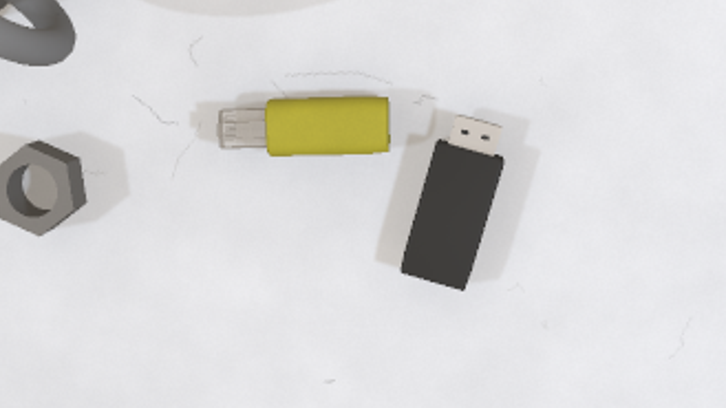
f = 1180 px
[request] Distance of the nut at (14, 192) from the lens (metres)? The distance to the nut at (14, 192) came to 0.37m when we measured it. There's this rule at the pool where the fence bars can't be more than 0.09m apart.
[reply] 0.37m, as you mentioned.
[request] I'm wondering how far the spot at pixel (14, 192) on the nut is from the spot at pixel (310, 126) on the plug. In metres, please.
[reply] I get 0.1m.
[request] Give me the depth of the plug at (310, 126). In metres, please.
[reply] 0.35m from the camera.
